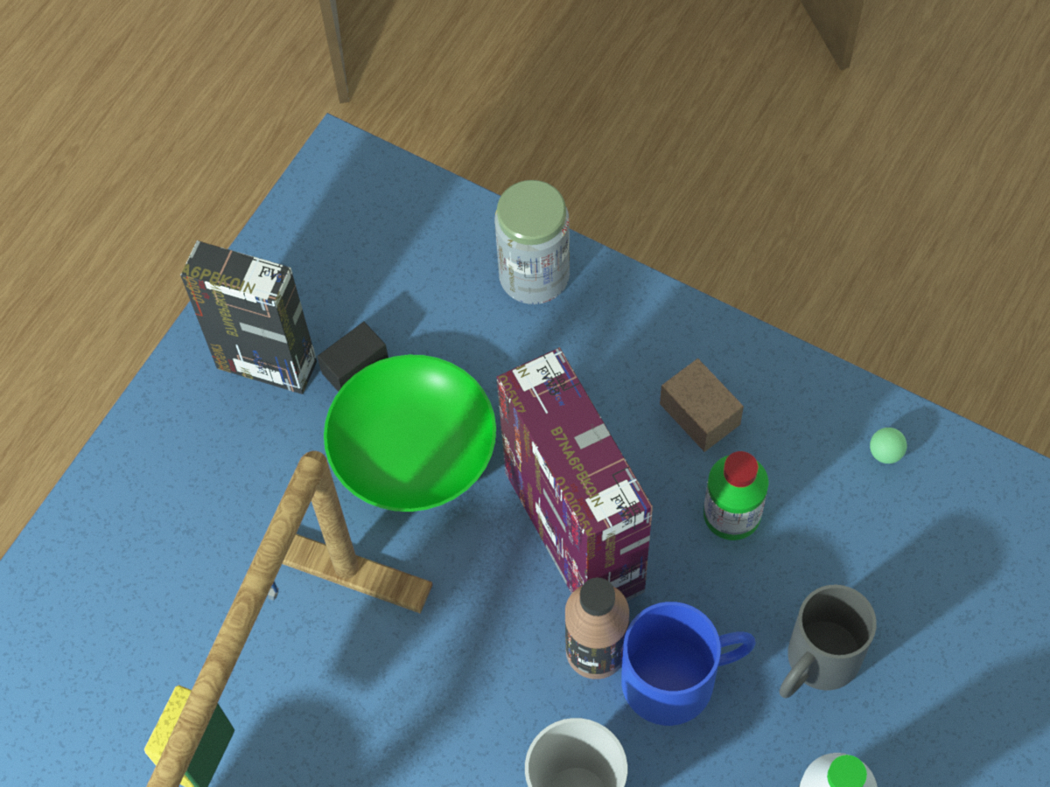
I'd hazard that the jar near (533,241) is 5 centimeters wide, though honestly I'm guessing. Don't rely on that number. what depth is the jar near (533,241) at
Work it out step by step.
True span ≈ 6.9 cm
Edge pixels: (497, 243), (569, 240)
Apparent span = √((569 - 497)² + (243 - 240)²) = 72 px
Focal length ≈ 1890 px
Distance from the camera = focal length · true span / apparent span = 1890 · 6.9 / 72 = 181.1 cm
